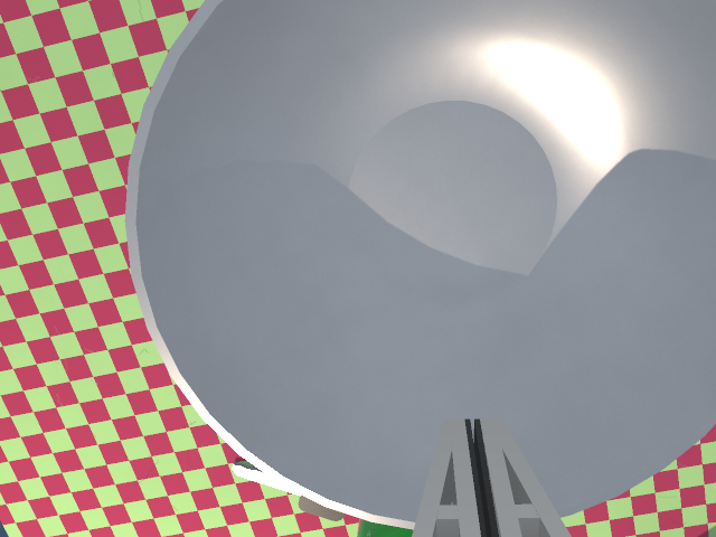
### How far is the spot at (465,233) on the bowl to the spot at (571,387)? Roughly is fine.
About 7 centimeters

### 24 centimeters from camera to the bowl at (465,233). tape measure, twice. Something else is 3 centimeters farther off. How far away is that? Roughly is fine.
27 centimeters

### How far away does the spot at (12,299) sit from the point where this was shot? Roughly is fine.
About 27 centimeters

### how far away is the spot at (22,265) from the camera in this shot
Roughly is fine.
About 26 centimeters

